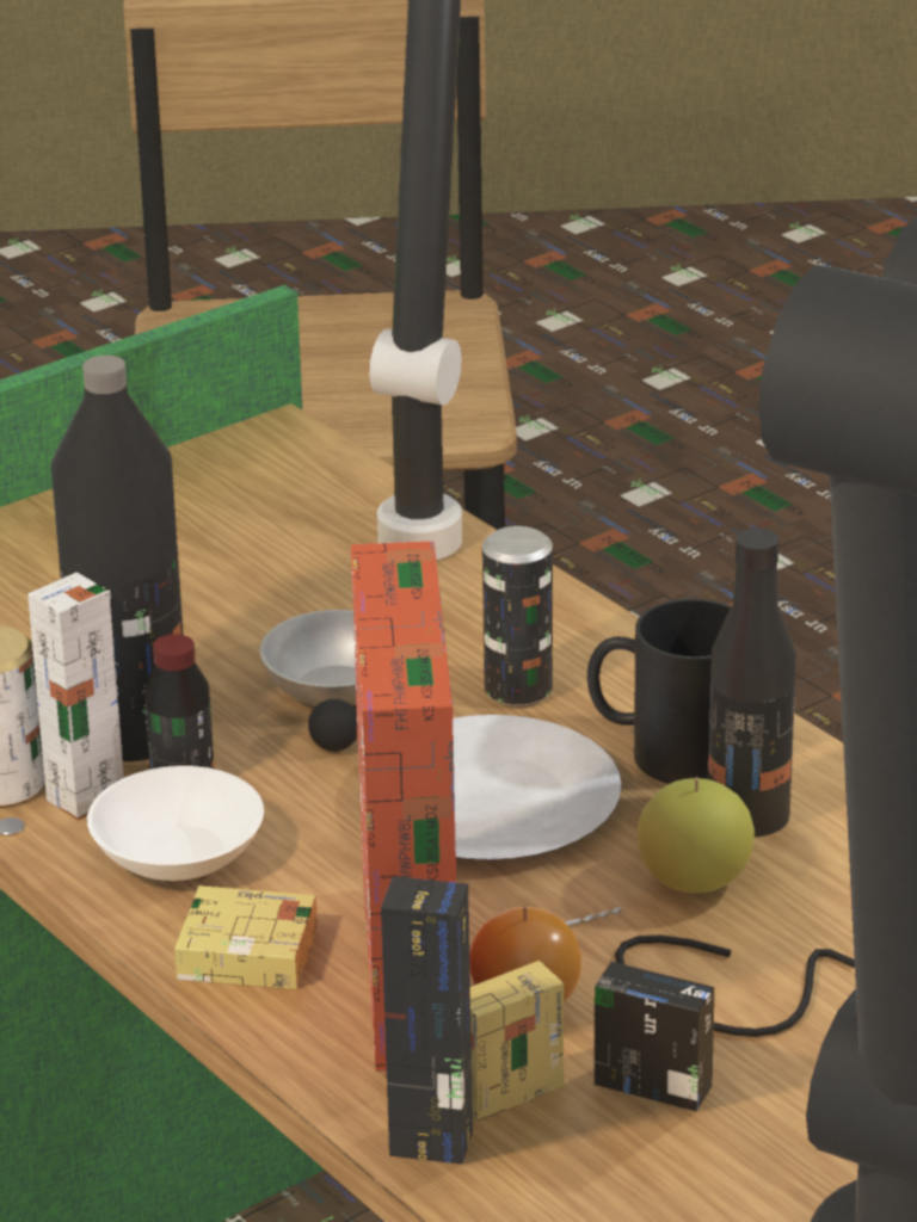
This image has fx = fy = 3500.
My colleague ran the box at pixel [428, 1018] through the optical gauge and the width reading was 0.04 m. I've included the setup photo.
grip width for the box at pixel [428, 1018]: 0.04 m.
